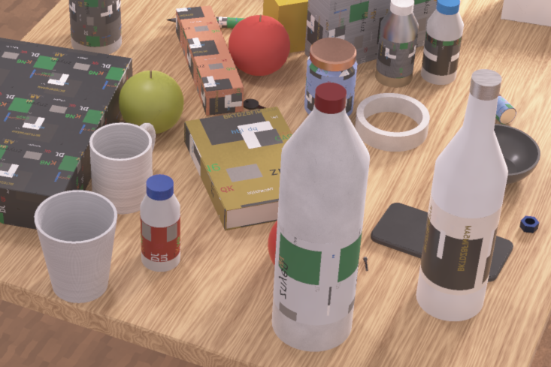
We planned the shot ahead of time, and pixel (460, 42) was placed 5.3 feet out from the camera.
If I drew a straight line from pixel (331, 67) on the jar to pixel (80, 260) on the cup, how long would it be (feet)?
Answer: 1.2
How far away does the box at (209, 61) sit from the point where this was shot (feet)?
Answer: 5.2
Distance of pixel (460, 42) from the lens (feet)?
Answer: 5.3
